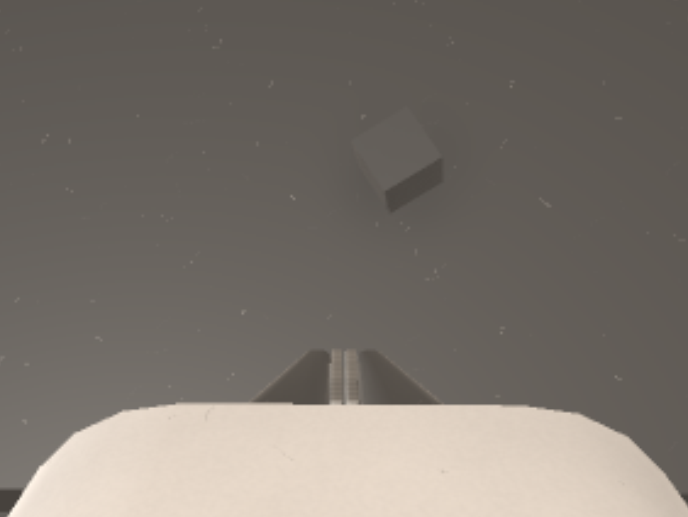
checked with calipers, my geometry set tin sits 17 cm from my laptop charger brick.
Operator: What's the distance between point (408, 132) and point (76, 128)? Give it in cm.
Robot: roughly 24.8 cm
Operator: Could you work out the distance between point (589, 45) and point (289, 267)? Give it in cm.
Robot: roughly 24.3 cm
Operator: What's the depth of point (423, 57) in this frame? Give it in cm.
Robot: roughly 47 cm
